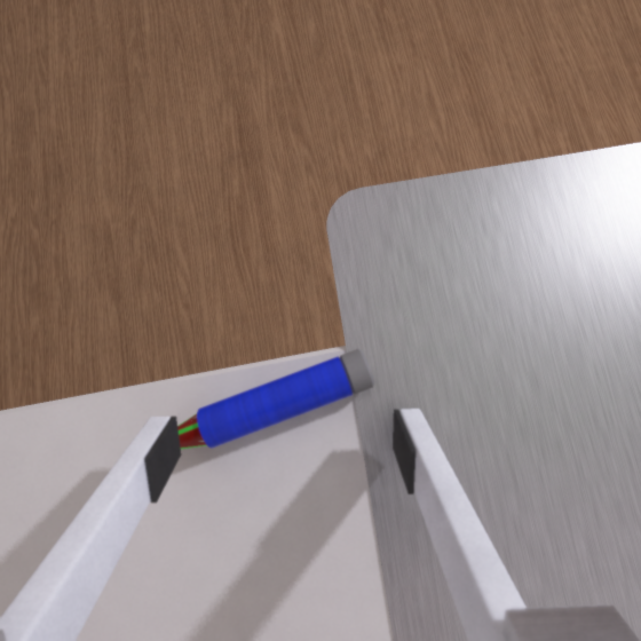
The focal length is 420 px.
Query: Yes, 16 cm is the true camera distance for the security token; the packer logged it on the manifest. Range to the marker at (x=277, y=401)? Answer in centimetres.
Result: About 14 cm
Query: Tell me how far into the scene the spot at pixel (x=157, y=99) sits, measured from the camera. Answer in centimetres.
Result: About 123 cm
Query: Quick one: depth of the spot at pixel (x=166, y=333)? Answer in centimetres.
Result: About 108 cm
